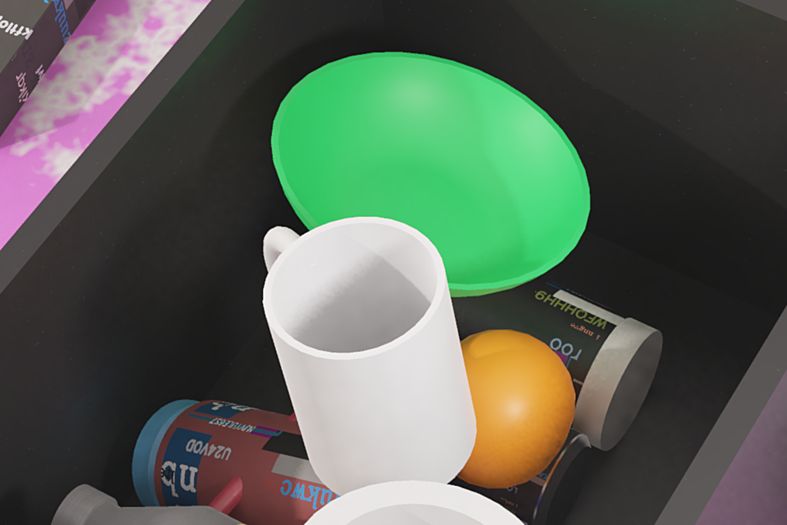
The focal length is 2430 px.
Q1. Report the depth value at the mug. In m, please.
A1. 0.934 meters

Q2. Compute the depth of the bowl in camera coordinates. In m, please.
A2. 1.106 meters

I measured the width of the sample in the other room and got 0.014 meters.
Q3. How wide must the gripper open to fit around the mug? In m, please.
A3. 0.07 meters

